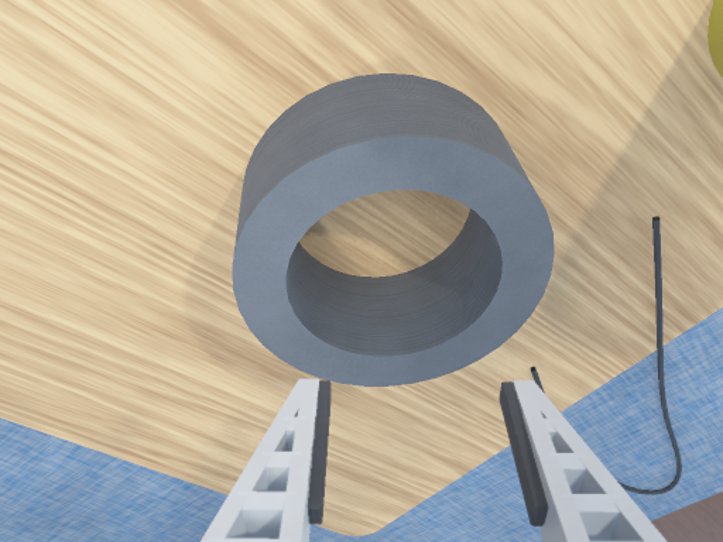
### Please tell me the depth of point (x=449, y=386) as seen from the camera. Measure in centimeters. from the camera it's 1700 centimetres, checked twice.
It looks closer to 32.8 centimetres, so I'd double-check that 1700 centimetres.

